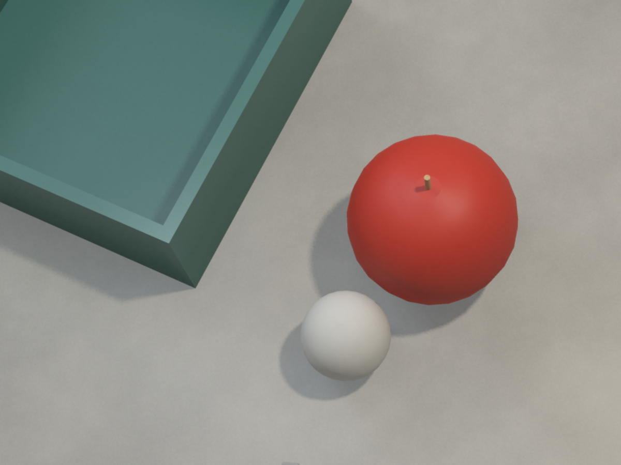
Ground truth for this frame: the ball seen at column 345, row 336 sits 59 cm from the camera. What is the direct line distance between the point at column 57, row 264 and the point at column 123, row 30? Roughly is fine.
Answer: 13 cm
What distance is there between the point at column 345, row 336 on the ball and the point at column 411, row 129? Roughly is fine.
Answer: 13 cm
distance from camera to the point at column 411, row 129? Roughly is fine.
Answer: 67 cm
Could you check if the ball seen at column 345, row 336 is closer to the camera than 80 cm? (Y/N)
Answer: Y
